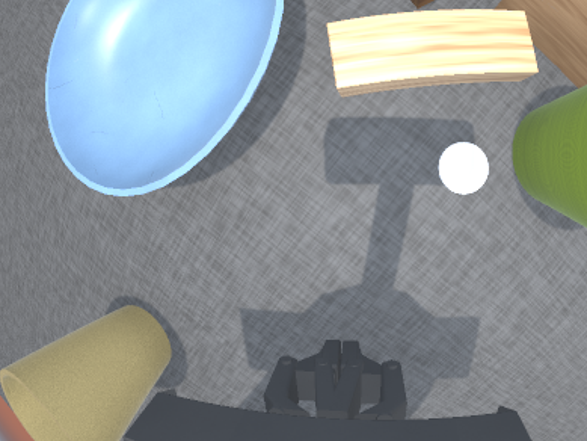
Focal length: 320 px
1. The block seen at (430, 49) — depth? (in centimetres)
About 10.1 cm.
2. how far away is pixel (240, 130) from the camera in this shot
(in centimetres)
14.5 cm.
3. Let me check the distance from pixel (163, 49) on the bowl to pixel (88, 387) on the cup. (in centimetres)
It comes to 16.1 cm.
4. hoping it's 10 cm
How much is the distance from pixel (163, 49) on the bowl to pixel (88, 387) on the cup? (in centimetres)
Just about 16.1 cm.
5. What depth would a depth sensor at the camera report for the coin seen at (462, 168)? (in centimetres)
The camera is 12.2 cm from the coin seen at (462, 168).
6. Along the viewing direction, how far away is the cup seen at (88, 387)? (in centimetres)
11.2 cm from the camera.
